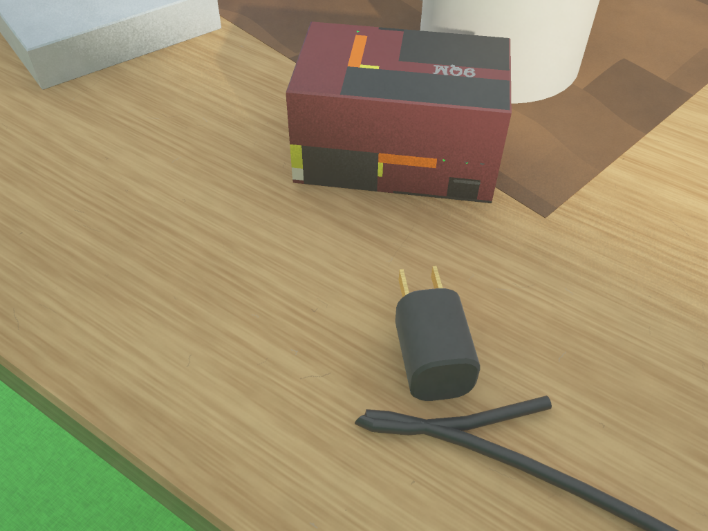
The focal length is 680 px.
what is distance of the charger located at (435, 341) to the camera 0.225 metres
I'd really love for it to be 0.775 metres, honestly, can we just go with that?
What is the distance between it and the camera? 0.225 metres
